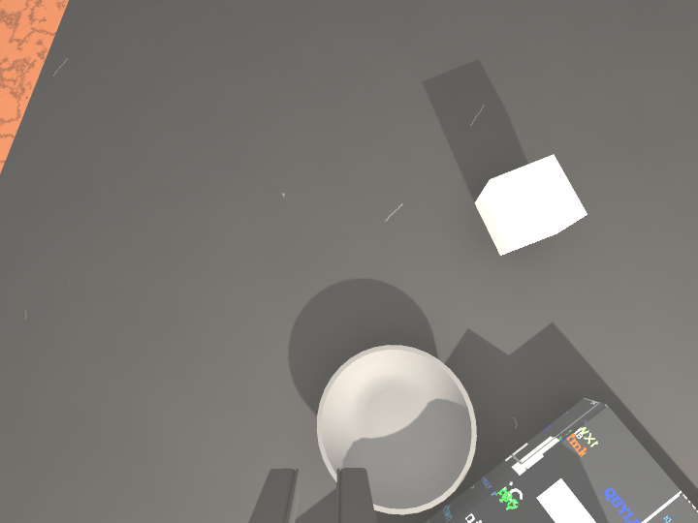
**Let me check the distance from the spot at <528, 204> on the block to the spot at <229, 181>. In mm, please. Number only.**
226

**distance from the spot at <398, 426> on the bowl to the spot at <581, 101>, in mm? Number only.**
281

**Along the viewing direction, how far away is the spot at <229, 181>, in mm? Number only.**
310

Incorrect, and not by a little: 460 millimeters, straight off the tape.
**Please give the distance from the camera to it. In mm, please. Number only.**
460

